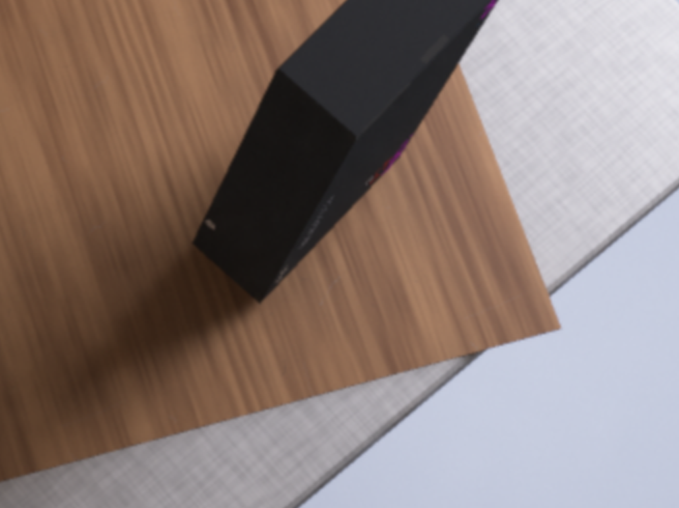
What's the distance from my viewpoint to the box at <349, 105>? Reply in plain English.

37.4 in or so.

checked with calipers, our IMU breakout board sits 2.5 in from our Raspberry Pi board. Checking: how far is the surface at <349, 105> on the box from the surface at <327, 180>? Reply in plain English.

Estimated: 1.7 in.

